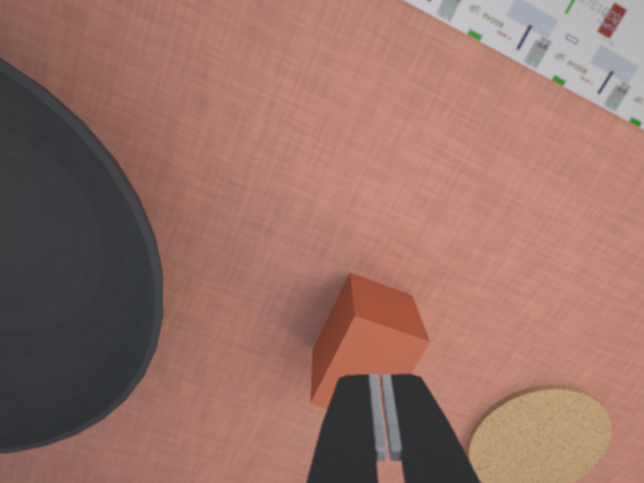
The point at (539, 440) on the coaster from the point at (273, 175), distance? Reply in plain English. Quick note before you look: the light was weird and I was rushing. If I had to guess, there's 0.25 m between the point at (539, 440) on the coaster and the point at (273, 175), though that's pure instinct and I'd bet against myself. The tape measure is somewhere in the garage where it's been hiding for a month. I get 0.226 m.
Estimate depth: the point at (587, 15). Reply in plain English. Looks like 0.981 m.
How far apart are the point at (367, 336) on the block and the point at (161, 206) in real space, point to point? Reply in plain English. About 0.112 m.
